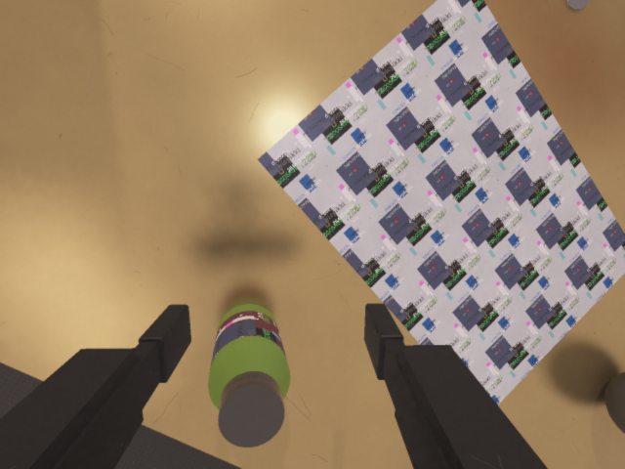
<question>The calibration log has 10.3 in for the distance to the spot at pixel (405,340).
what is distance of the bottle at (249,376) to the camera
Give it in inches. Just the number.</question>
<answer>6</answer>
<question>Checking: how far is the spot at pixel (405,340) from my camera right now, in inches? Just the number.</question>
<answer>10.3</answer>
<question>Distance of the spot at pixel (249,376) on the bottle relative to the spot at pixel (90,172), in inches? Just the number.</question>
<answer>6.1</answer>
